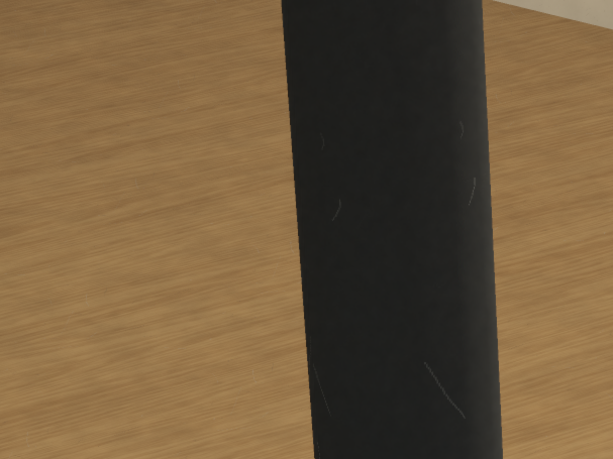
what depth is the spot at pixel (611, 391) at About 378.2 cm.
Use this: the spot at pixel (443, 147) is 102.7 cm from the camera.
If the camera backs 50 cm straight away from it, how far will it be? Going by the figure you gave, it's 152.7 cm.
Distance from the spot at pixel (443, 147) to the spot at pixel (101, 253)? Straight line: 329.9 cm.
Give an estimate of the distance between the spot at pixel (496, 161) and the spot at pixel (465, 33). I get 362.9 cm.
